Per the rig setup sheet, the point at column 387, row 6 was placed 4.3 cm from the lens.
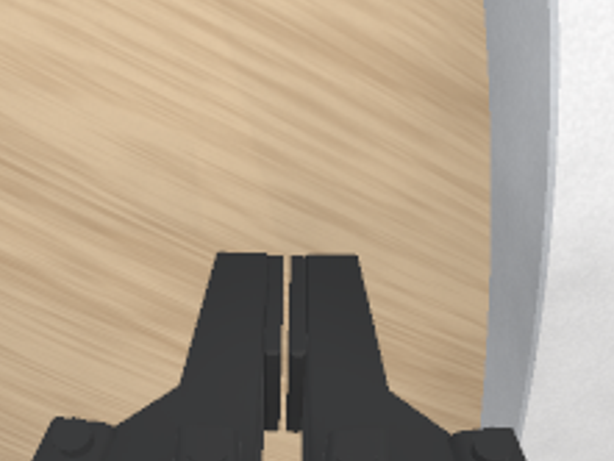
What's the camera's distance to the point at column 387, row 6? Using the given value, 4.3 cm.
